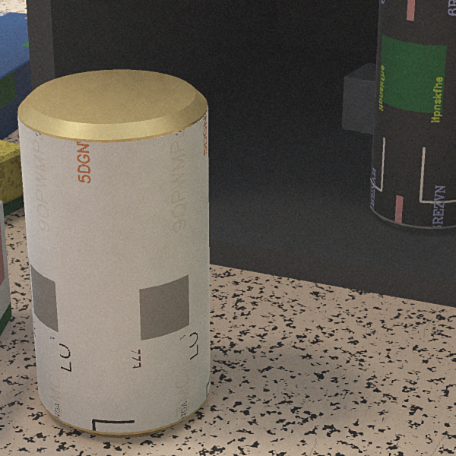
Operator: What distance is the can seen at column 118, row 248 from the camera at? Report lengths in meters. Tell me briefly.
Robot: 0.431 metres from the camera.
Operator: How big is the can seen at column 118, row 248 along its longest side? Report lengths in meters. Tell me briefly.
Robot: 0.133 metres or so.
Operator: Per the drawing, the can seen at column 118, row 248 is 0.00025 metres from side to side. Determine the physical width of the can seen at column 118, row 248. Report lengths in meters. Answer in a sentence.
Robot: That 0.00025 metres doesn't fit this picture. I'd estimate 0.064 metres.
